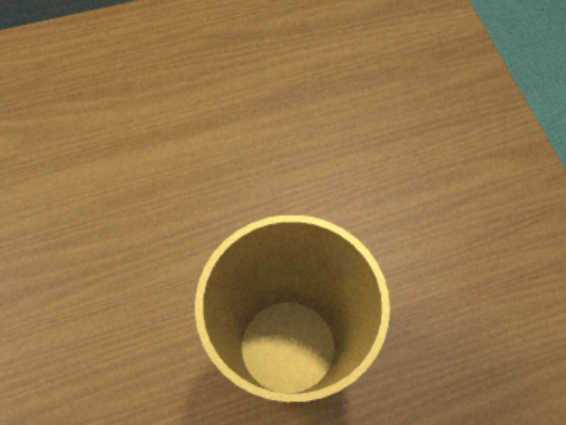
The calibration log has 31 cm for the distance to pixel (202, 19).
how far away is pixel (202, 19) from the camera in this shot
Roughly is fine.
31 cm
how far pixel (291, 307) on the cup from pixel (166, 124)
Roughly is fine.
11 cm
